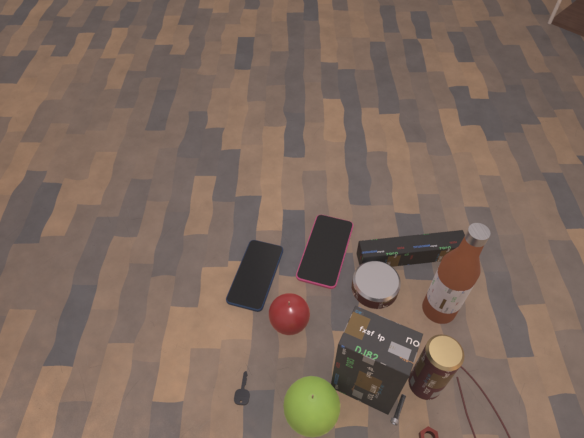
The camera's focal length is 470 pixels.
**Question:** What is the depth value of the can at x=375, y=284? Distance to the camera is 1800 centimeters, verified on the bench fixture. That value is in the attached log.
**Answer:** That 1800 centimeters doesn't fit this picture. I'd estimate 82.4 centimeters.

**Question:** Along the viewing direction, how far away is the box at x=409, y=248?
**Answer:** Roughly 86.1 centimeters.

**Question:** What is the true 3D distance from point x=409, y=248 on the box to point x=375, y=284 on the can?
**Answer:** Roughly 9.9 centimeters.

